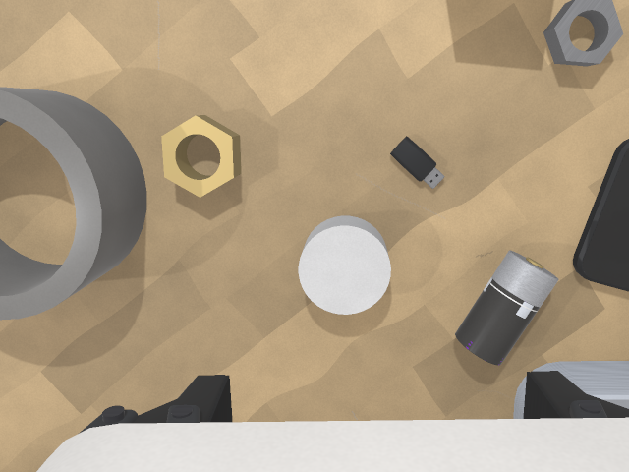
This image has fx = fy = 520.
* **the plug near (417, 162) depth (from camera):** 10 in.
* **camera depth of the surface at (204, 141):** 10 in.
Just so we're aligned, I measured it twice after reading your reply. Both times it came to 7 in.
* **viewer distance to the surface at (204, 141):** 7 in.
